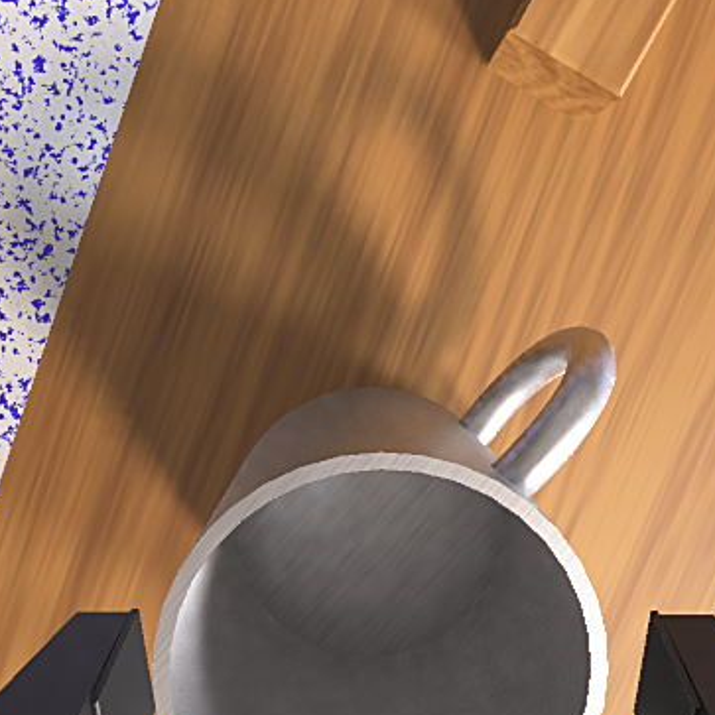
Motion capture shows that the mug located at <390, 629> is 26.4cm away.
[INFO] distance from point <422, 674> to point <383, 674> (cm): 1.4
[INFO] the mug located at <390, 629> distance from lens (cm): 26.4
